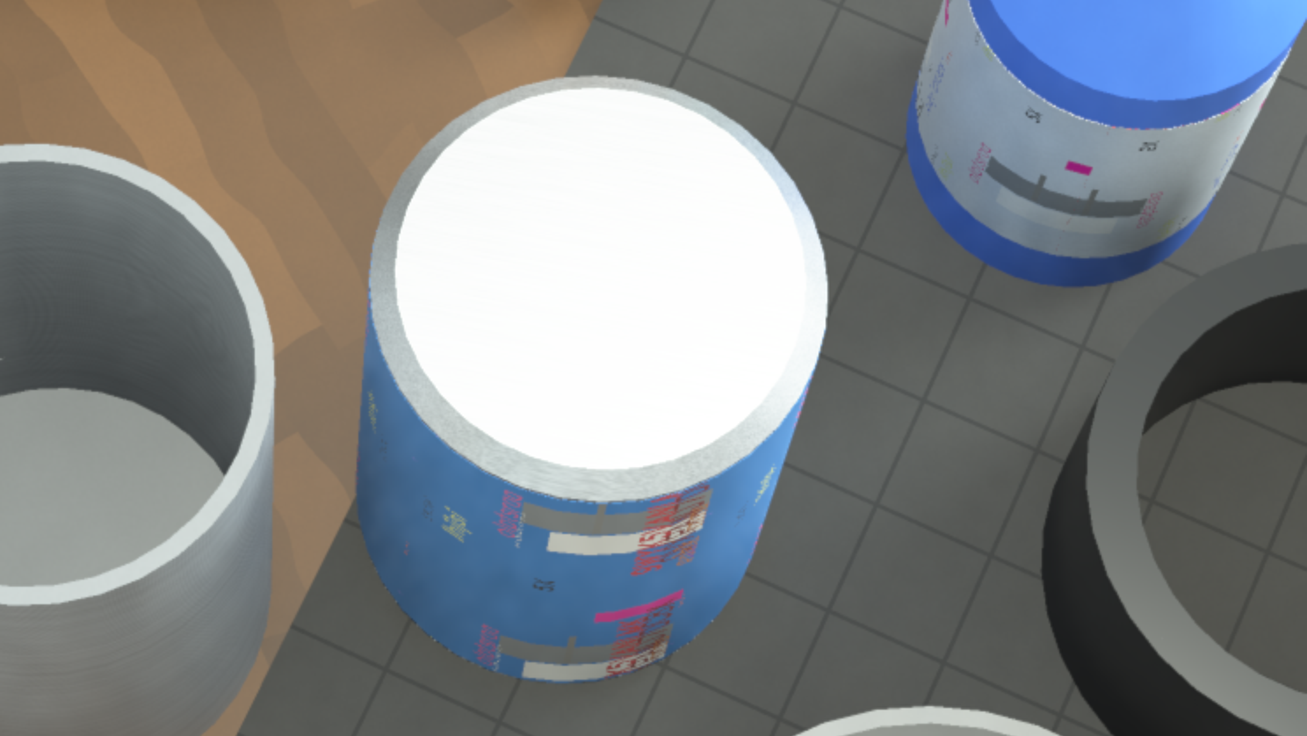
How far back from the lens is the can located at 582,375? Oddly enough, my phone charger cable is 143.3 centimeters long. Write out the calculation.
Real size ≈ 7.1 cm
Endpoints: (363, 360), (802, 400)
Apparent size = √((802 − 363)² + (400 − 360)²) = 441 px
Focal length ≈ 4490 px
Distance = focal length × real size / apparent size = 4490 × 7.1 / 441 = 72.3 cm
